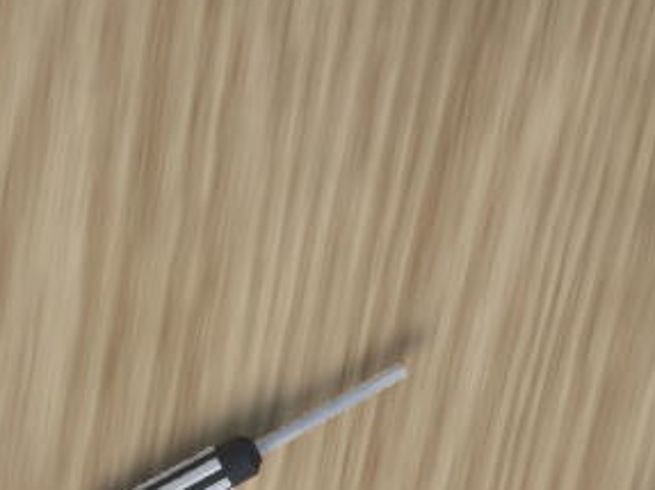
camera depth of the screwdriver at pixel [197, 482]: 19.4 cm
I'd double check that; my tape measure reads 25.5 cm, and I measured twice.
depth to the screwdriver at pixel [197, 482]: 25.5 cm
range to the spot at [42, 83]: 25.1 cm
